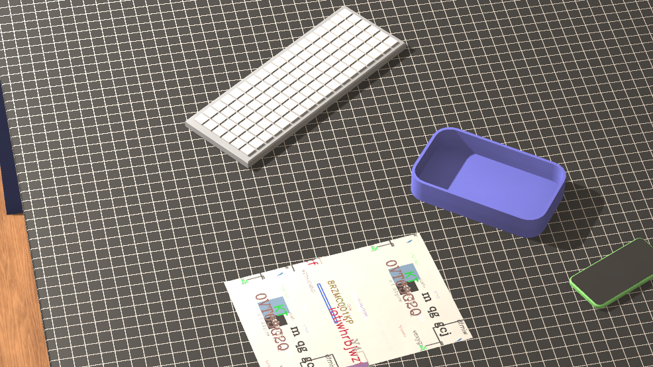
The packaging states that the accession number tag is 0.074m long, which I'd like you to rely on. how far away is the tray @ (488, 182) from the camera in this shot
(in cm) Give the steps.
Physical span ~ 22.2 cm
Edge pixels: (419, 157), (557, 206)
Span in the image = sqrt((557 - 419)**2 + (206 - 157)**2) = 146 px
Focal length ~ 2350 px
Distance from the camera = focal length * physical span / span in the image = 2350 * 22.2 / 146 = 357.3 cm
